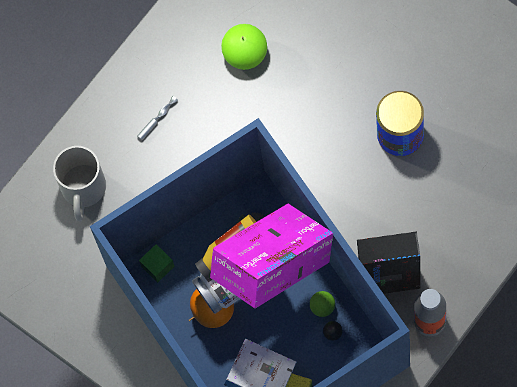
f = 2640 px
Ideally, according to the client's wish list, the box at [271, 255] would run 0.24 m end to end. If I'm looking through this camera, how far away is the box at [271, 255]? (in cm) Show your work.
Actual span: about 17.3 cm
Endpoints: (222, 285), (319, 224)
Span in the image = sqrt((319 - 222)^2 + (285 - 224)^2) = 115 px
Depth = focal length * actual span / span in the image = 2640 * 17.3 / 115 = 397.1 cm
